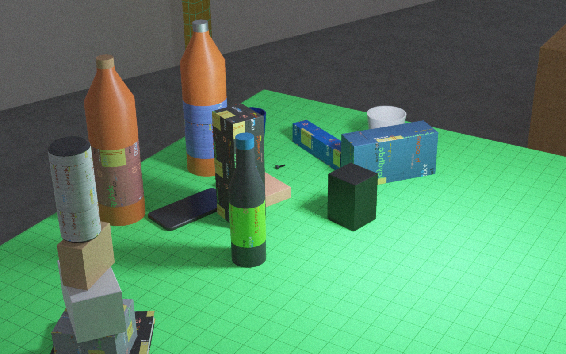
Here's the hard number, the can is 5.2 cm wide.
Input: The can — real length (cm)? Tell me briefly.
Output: The true length of the can, not its pixel size, is 13.9 cm.
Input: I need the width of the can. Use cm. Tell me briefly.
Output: The can measures 5.2 cm across.
